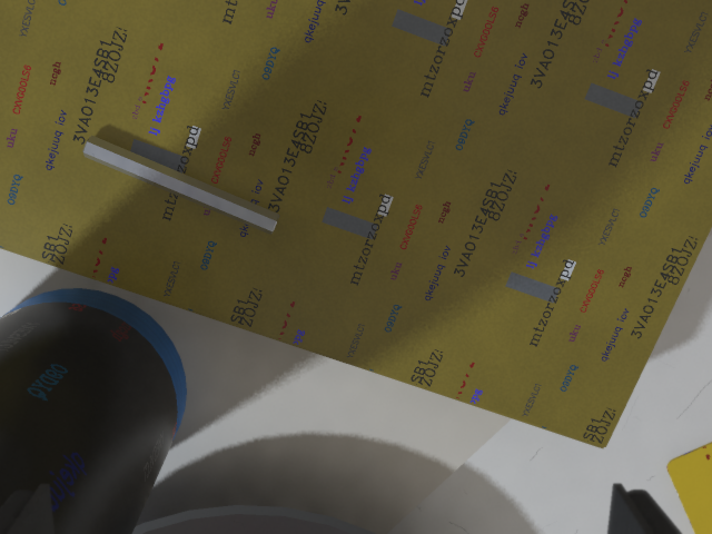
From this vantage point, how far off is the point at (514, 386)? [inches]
8.3 inches.
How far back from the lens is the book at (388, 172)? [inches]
7.7 inches.
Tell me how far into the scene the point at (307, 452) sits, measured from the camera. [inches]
9.8 inches.
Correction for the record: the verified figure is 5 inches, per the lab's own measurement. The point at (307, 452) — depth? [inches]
5 inches.
